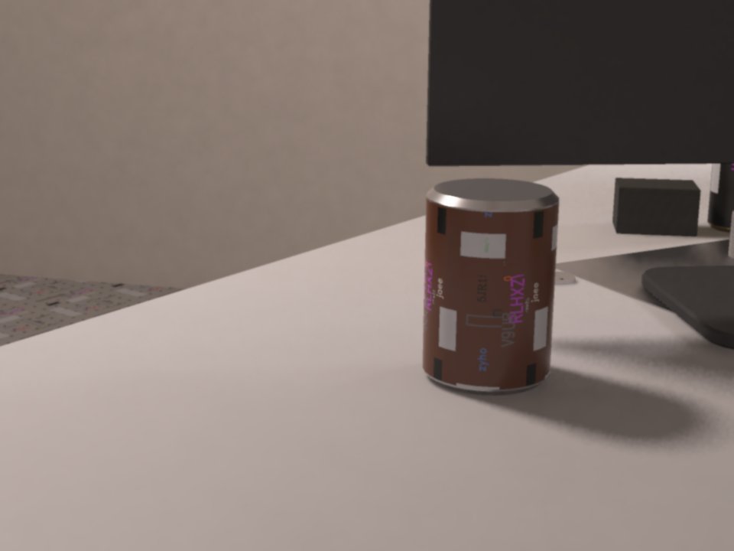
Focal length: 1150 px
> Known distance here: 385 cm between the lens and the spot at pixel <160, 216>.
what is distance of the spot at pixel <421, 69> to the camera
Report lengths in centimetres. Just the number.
352
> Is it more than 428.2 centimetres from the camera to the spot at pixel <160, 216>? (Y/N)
N
